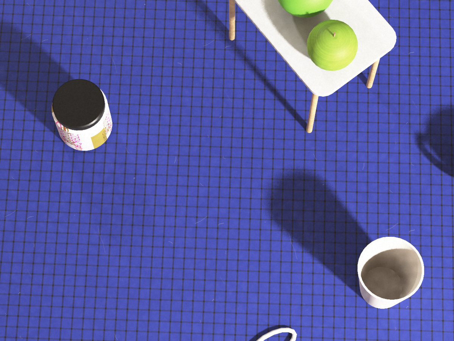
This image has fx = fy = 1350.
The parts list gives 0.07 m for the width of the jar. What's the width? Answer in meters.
0.07 m.
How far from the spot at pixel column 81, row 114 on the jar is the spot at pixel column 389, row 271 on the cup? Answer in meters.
0.44 m.
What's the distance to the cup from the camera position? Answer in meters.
1.73 m.
